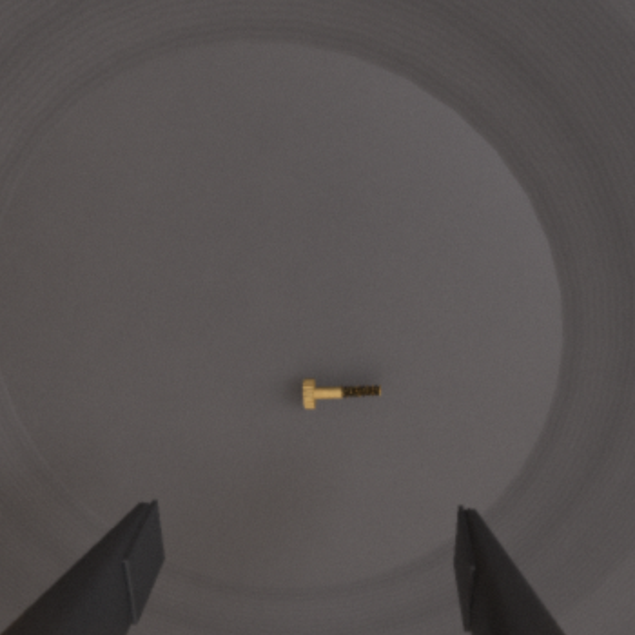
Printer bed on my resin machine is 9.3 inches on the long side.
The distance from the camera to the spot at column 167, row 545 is 7 inches.
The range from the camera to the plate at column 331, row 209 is 6 inches.
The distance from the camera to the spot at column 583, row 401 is 6 inches.
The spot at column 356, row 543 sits 7 inches from the camera.
